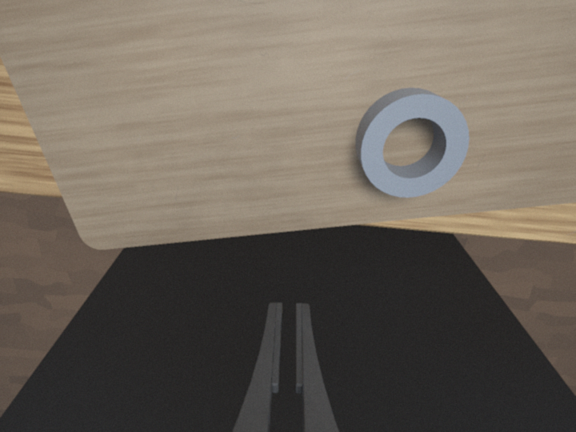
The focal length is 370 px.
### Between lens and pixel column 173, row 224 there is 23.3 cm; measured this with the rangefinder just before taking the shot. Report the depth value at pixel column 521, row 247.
122.8 cm

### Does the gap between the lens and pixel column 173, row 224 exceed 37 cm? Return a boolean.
False

